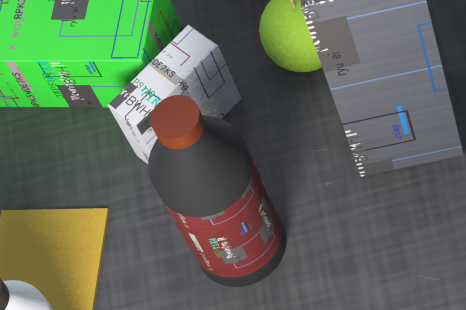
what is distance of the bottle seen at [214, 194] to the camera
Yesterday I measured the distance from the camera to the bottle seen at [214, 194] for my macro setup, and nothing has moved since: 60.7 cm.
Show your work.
Depth ≈ 60.7 cm (your figure)
So the depth is 60.7 cm.
